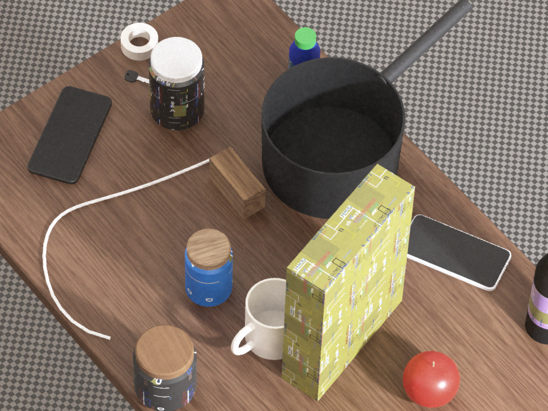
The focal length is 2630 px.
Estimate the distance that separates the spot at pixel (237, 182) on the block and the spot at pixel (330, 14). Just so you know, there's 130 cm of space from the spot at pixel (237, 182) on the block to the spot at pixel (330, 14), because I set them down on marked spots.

130 cm

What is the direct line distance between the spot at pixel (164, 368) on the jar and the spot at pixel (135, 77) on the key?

54 cm

